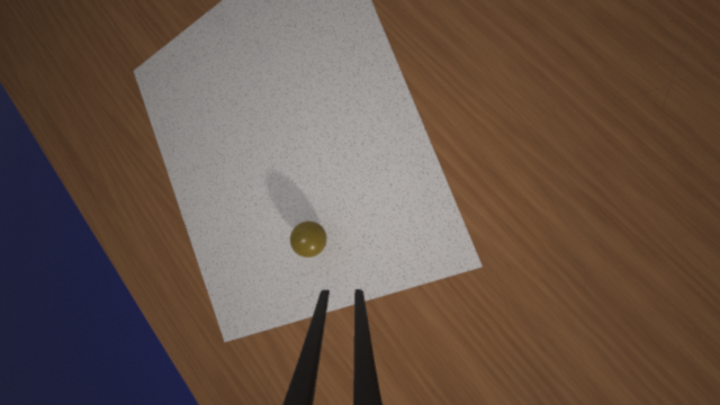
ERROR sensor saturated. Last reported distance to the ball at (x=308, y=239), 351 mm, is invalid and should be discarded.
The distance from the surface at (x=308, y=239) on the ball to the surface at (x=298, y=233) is 13 mm.
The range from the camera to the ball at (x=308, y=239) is 293 mm.
